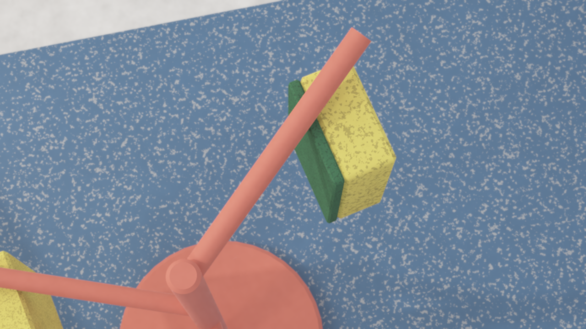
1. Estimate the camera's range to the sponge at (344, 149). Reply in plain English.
Its depth is about 51.6 centimeters.
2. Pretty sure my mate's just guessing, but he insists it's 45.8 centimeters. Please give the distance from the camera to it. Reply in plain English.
Somewhere near 51.6 centimeters.
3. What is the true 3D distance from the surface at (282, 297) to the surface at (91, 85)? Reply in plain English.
It's about 23.7 centimeters.
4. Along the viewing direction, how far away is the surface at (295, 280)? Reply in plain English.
I'd estimate 81.3 centimeters.
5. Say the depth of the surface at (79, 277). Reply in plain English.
It's roughly 82.7 centimeters from the lens.
